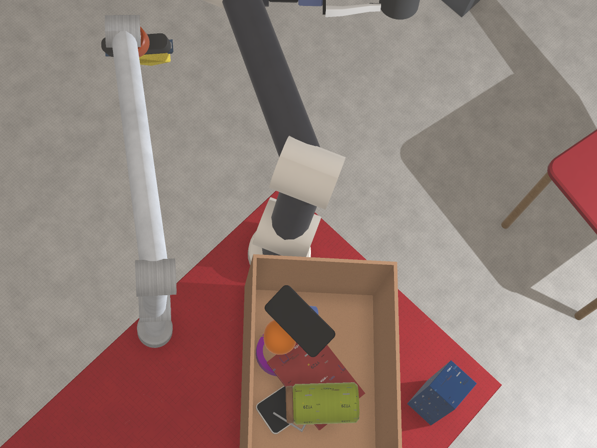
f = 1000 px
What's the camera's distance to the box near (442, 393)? 2.01 m
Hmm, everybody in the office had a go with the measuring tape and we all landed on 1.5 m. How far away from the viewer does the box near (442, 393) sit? 1.5 m
